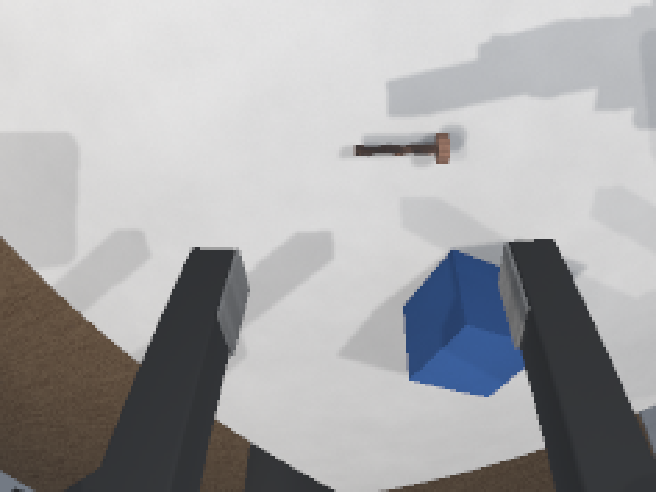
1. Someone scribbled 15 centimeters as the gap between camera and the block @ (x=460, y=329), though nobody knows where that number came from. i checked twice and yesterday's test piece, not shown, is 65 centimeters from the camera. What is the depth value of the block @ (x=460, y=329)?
15.9 centimeters
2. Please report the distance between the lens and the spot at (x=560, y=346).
7.6 centimeters
